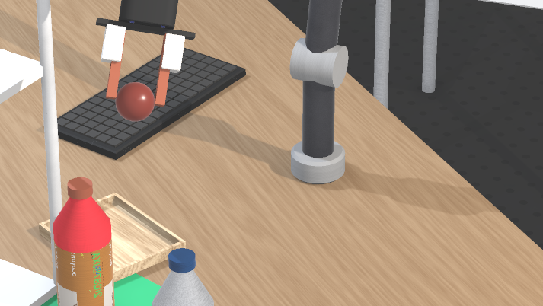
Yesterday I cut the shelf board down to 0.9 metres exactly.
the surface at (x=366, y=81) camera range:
4.7 metres.
